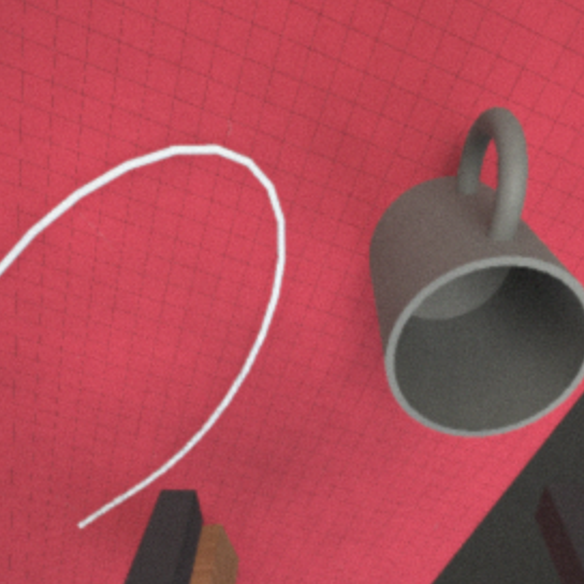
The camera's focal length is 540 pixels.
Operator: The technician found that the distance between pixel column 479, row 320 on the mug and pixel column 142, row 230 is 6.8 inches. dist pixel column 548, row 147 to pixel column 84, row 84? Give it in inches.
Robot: about 7.9 inches
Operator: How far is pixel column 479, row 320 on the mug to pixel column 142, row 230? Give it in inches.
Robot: 6.8 inches
